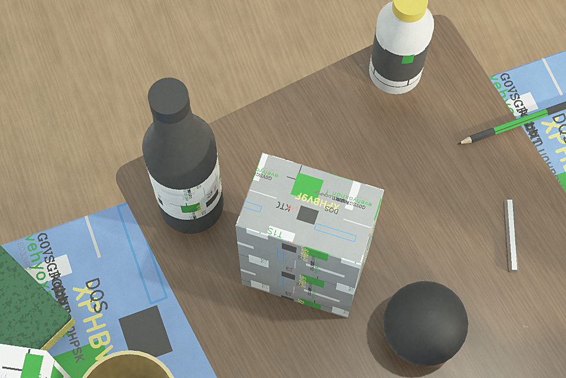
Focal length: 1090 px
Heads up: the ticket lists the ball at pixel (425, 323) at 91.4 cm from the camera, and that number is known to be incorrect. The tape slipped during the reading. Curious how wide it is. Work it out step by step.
Distance from the camera ≈ 92.7 cm
Endpoints: (395, 293), (455, 353)
Span in pixels = sqrt((455 - 395)^2 + (353 - 293)^2) = 85 px
Physical span = distance from the camera * span in pixels / focal length = 92.7 * 85 / 1090 = 7.2 cm
